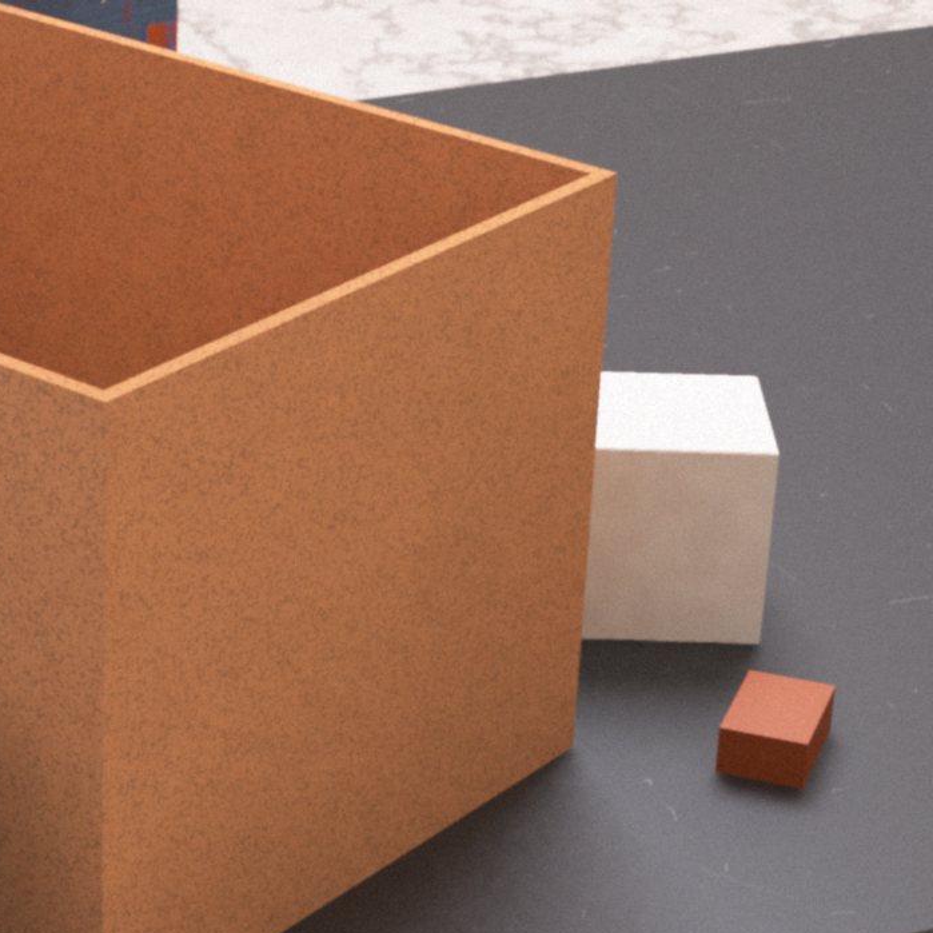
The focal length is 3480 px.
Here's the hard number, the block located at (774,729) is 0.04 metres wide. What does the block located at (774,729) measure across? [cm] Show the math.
True size = 4.0 cm (given)
So the width is 4.0 cm.
